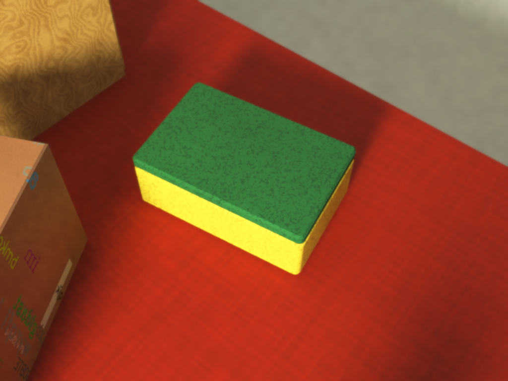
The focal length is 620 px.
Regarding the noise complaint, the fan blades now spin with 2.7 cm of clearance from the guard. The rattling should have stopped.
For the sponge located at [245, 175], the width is 6.4 cm.
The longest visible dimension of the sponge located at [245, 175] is 9.2 cm.
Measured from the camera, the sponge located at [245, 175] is 27.7 cm away.
